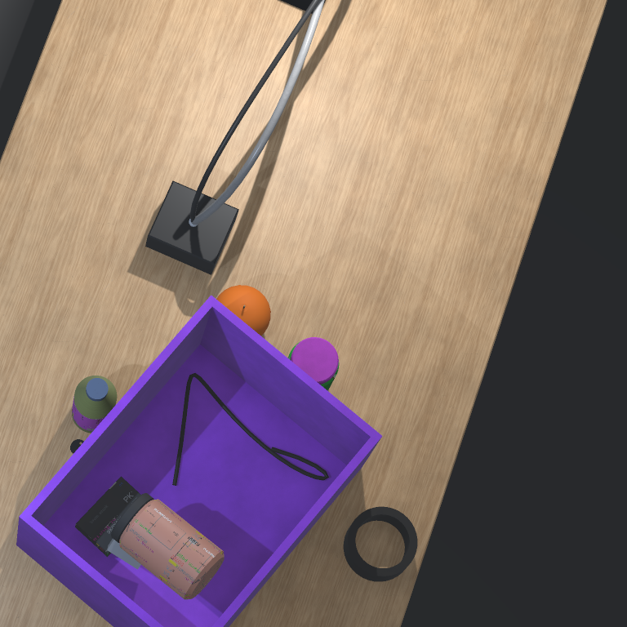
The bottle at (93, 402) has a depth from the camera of 4.09 m.
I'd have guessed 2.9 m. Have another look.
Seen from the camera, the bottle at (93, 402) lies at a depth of 4.09 m.
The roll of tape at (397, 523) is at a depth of 4.19 m.
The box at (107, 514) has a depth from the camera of 4.15 m.
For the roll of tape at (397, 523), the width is 0.1 m.
